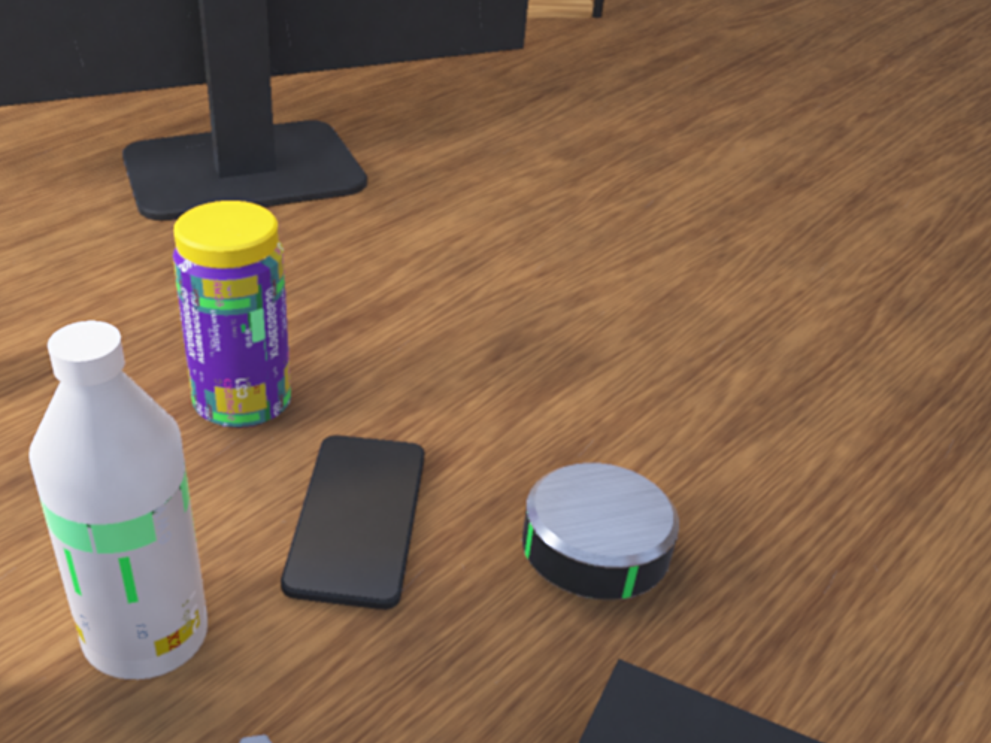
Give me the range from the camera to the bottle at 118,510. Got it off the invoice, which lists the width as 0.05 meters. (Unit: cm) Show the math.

Real size ≈ 5.0 cm (given)
Edge pixels: (46, 517), (186, 482)
Size in the image = √((186 - 46)² + (517 - 482)²) = 144 px
Focal length ≈ 1010 px
Distance = focal length × real size / size in the image = 1010 × 5.0 / 144 = 35.1 cm
